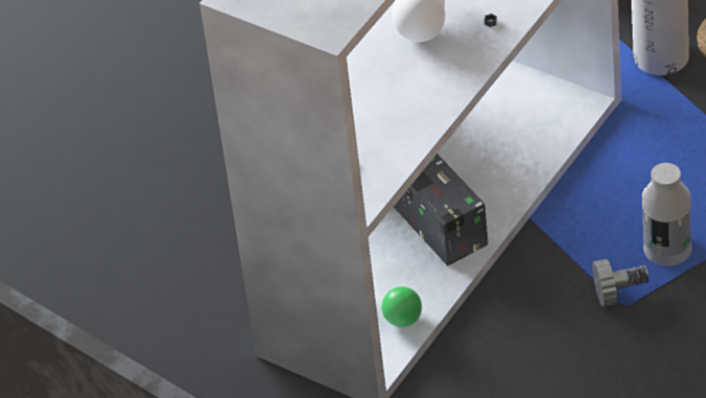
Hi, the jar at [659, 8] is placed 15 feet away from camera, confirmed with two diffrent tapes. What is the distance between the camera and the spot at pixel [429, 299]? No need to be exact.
about 14 feet
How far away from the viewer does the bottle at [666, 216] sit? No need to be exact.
about 14 feet
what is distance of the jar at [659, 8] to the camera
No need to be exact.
15 feet
